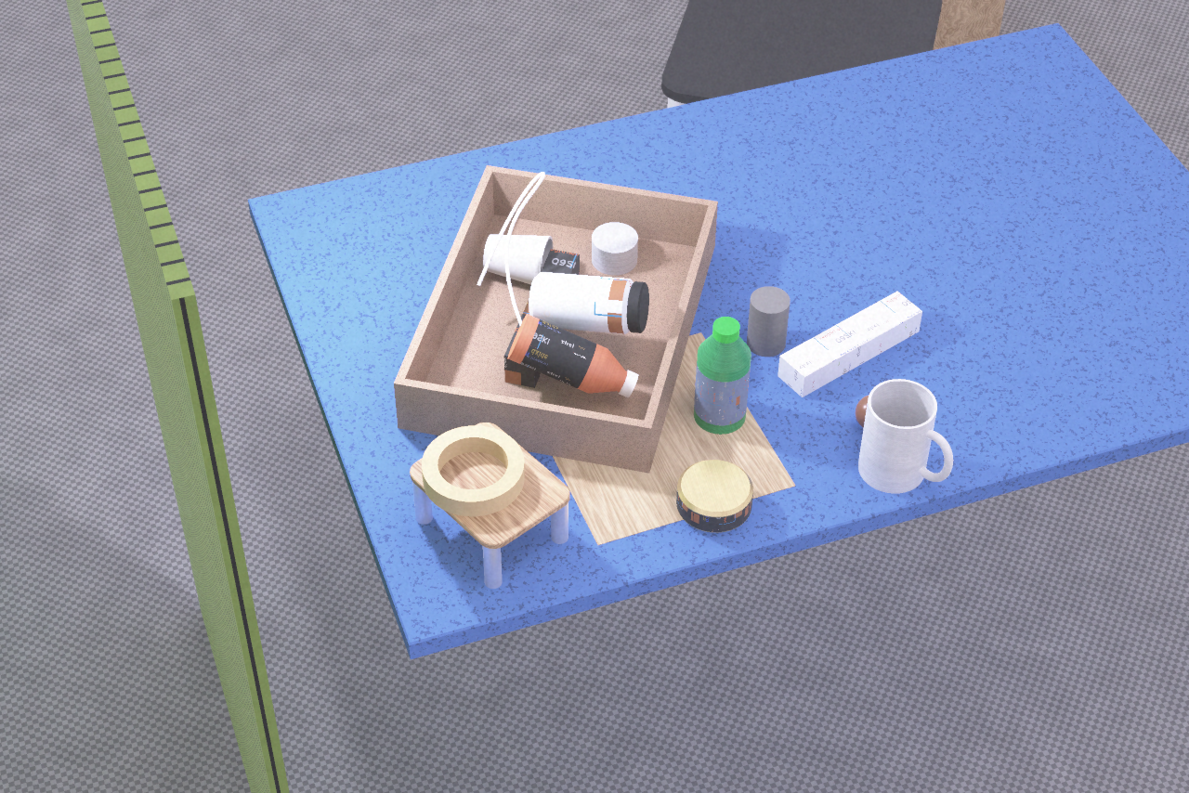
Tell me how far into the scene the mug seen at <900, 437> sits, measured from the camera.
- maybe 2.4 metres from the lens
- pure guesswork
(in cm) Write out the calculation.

True span ≈ 8.7 cm
Edges: (861, 447), (934, 424)
Span in pixels = √((934 - 861)² + (447 - 424)²) = 77 px
Focal length ≈ 1980 px
Distance from the camera = focal length × true span / span in pixels = 1980 × 8.7 / 77 = 223.7 cm
